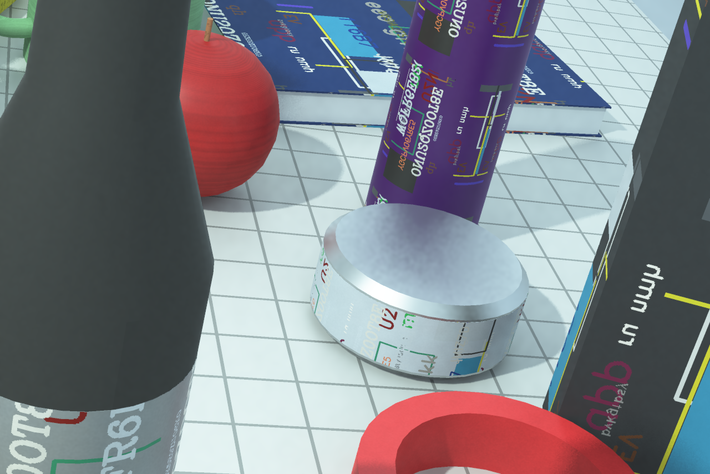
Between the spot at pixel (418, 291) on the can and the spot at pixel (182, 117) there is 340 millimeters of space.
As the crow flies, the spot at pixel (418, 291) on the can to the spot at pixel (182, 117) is 340 millimeters.
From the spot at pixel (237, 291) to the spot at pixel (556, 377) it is 183 millimeters.
